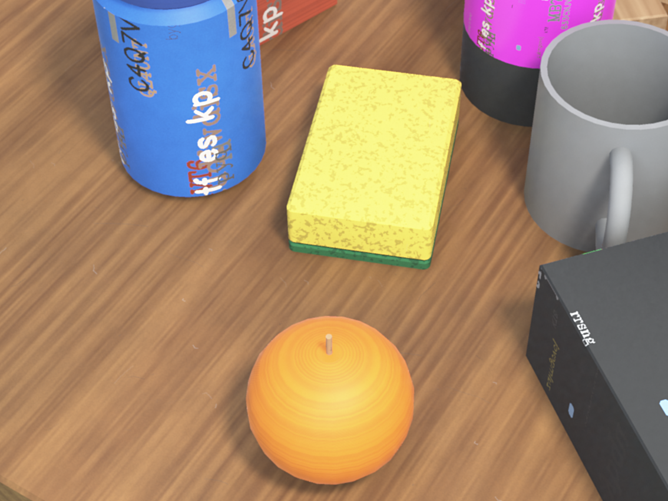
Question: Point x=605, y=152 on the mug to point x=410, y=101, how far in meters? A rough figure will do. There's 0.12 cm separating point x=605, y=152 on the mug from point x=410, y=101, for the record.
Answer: That 0.12 cm doesn't fit this picture. I'd estimate 0.12 meters.

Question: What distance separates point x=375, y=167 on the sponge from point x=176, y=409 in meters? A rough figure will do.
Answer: 0.15 meters

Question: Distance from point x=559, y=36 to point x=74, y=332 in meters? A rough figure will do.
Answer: 0.26 meters

